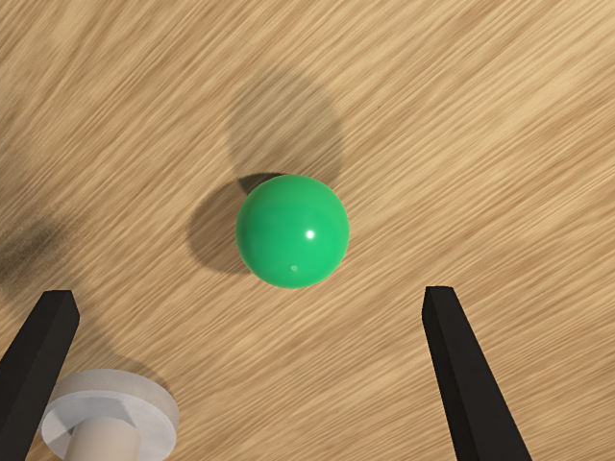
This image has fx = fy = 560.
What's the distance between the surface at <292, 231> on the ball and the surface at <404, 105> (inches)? ~3.2 inches.
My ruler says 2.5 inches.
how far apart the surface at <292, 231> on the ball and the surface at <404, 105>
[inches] 2.5 inches.
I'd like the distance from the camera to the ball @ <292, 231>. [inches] ~7.5 inches.
